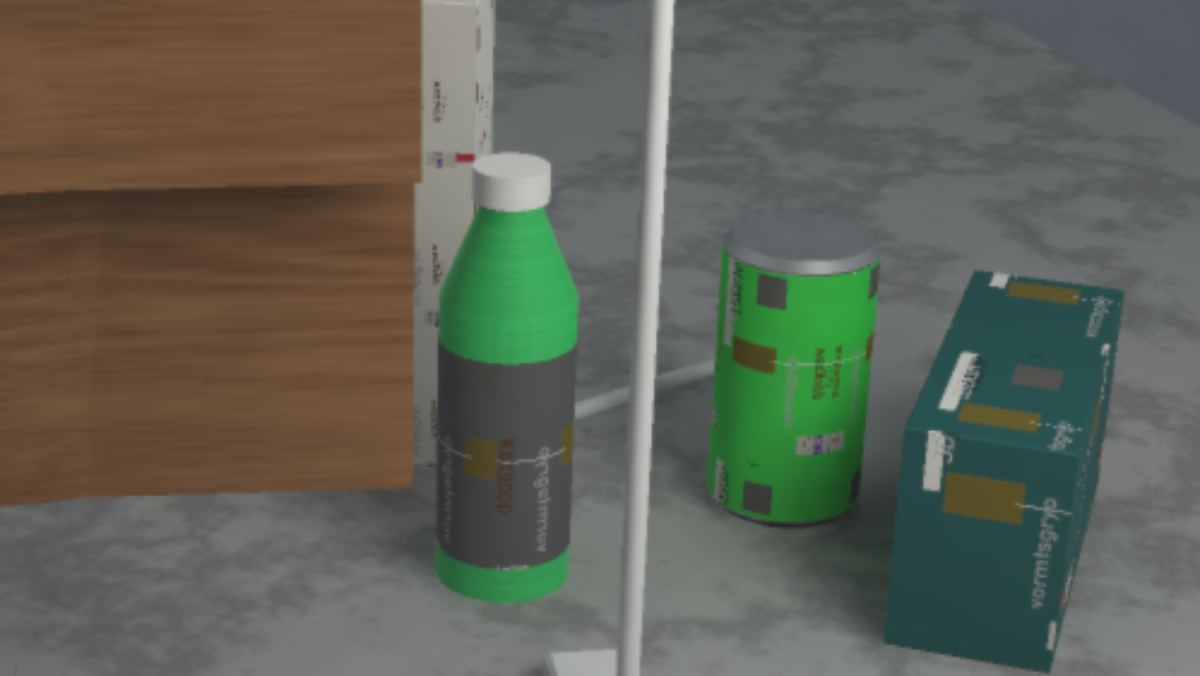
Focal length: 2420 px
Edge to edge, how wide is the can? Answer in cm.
6.4

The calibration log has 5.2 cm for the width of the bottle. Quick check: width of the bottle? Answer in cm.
5.2

